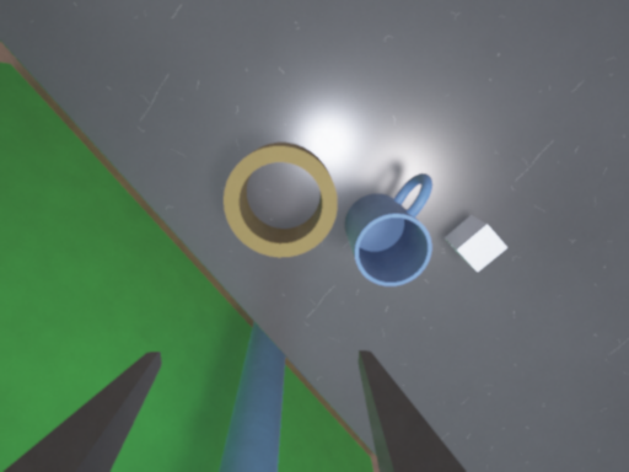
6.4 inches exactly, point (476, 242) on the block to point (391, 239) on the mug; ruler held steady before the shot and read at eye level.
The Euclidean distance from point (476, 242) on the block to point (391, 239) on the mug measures 6.4 inches.
